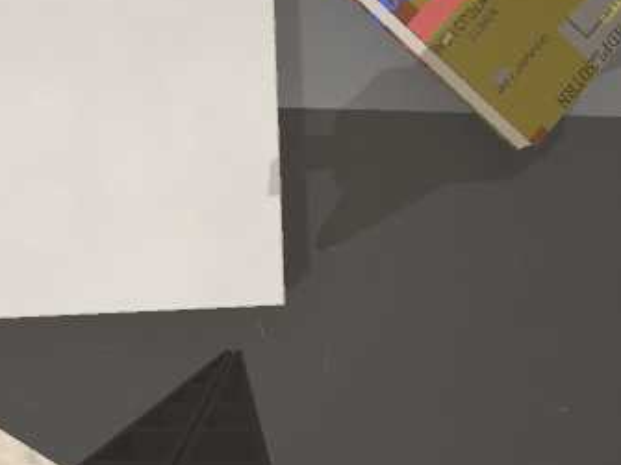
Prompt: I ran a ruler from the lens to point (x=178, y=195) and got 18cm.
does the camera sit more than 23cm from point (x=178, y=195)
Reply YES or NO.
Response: NO

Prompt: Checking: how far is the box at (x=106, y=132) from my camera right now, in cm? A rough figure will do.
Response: Around 18cm

